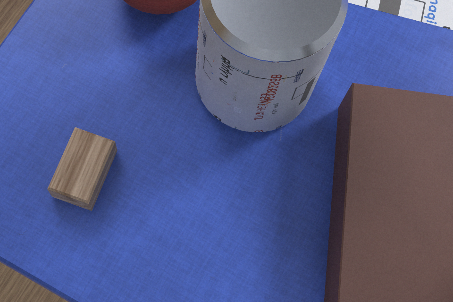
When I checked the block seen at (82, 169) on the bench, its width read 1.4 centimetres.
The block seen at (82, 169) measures 1.4 centimetres across.
